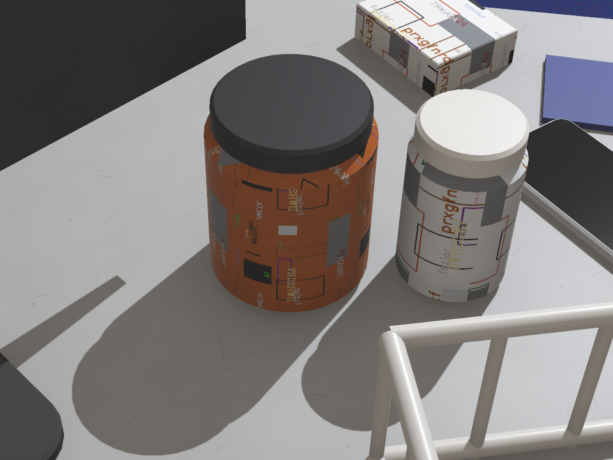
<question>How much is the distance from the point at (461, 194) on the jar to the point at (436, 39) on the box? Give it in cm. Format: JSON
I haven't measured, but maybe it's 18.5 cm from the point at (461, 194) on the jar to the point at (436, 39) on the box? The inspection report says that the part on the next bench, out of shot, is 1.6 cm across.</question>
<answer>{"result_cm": 22.2}</answer>
